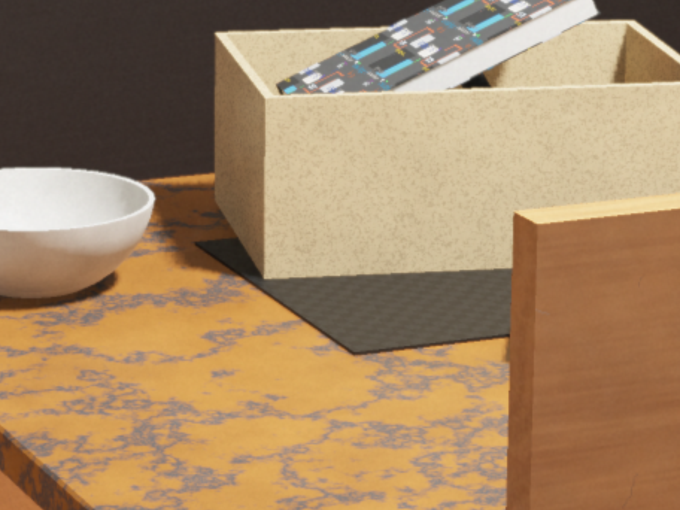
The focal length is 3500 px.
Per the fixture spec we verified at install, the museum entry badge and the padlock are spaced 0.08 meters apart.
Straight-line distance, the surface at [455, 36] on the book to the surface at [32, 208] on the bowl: 0.3 meters.
